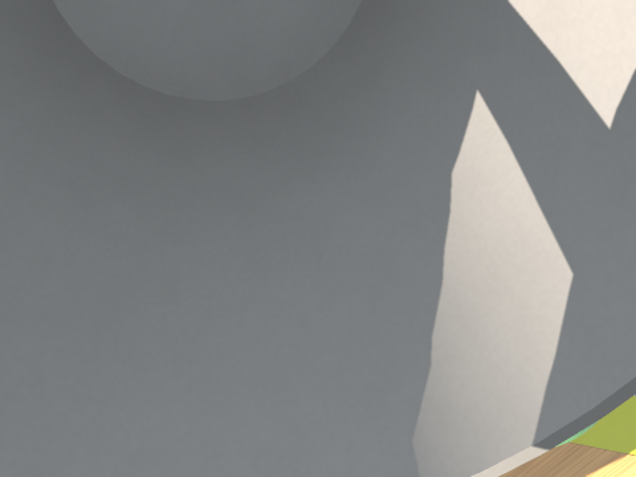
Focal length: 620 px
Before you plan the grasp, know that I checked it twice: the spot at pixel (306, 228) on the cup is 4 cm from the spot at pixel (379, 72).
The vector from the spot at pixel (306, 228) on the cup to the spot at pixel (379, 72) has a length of 4 cm.
